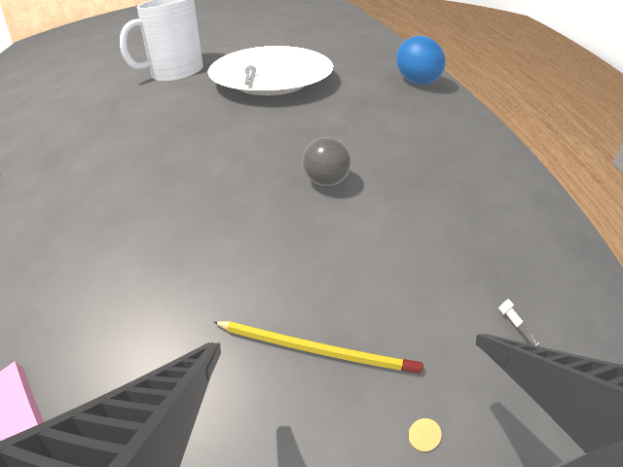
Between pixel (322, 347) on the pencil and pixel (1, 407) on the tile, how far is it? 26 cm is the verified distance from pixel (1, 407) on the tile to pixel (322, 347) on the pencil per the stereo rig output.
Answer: I get 26 cm.
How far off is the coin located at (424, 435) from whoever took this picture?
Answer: 21.2 cm from the camera.
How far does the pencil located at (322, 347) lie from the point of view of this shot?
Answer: The camera is 25 cm from the pencil located at (322, 347).
